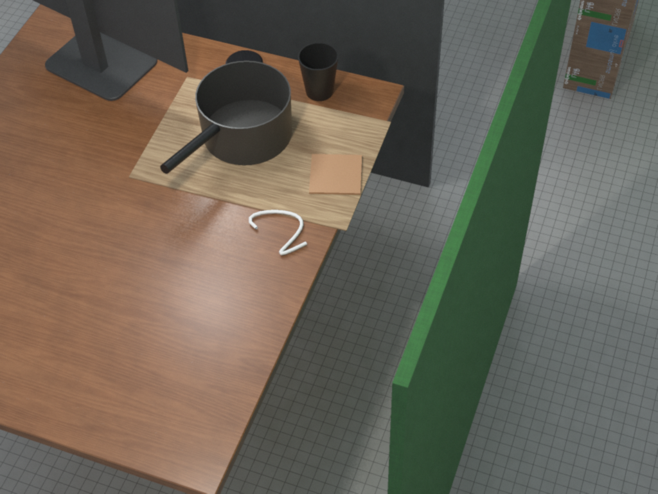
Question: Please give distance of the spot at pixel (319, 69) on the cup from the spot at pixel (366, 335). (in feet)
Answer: About 2.5 ft

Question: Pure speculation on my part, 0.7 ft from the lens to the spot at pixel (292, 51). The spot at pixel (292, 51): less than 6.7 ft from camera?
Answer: No

